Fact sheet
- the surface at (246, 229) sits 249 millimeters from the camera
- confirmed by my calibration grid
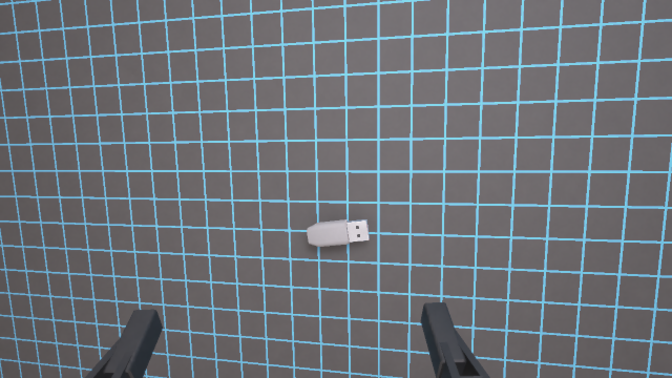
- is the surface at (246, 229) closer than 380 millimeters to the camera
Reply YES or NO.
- YES
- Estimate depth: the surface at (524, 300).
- ~222 millimeters
